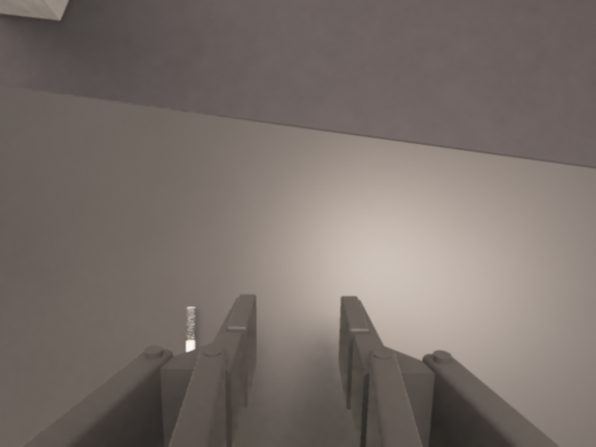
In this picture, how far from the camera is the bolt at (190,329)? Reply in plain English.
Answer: About 192 millimetres.
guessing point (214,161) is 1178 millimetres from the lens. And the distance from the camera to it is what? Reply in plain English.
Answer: The camera is 221 millimetres from point (214,161).
